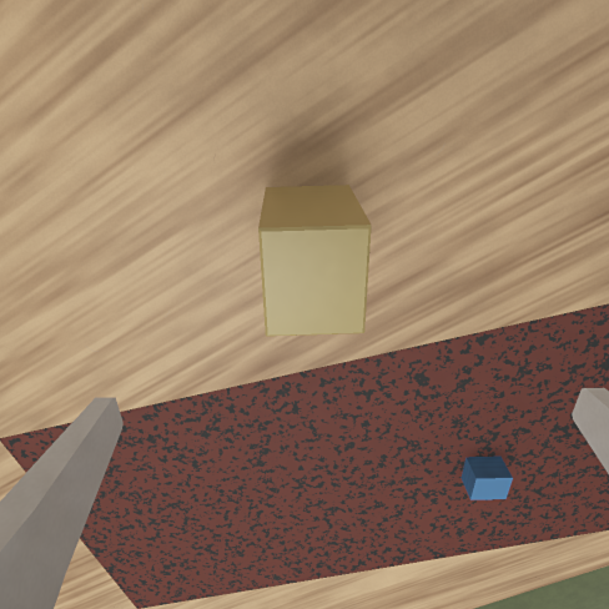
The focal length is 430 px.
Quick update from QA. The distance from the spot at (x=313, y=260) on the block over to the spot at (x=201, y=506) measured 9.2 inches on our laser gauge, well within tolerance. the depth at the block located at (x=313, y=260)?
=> It's 6 inches away.
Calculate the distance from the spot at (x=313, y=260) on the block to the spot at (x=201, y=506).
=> Based on your figure, 9.2 inches.
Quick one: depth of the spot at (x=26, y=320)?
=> The camera is 9 inches from the spot at (x=26, y=320).
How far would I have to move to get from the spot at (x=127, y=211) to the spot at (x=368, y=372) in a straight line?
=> It comes to 6.2 inches.
